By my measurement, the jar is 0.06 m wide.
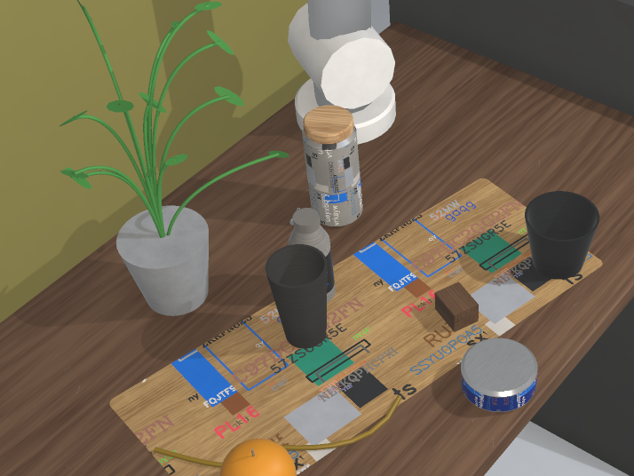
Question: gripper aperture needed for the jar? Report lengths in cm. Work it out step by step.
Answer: Actual size ≈ 6.0 cm (your figure)
So the width is 6.0 cm.
